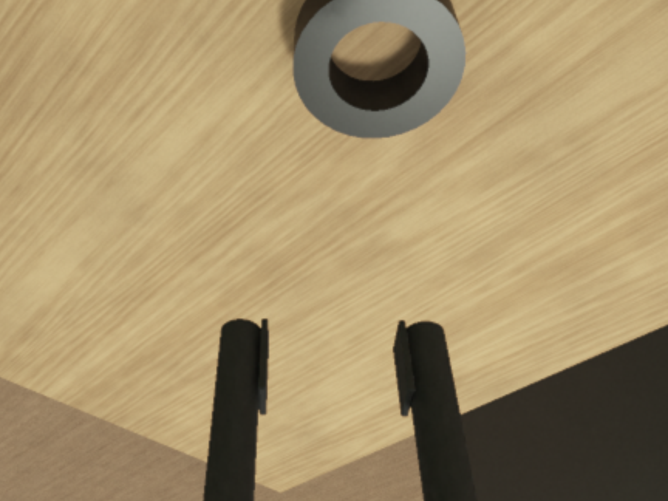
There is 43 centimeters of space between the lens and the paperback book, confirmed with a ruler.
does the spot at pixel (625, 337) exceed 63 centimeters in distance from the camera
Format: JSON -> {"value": false}
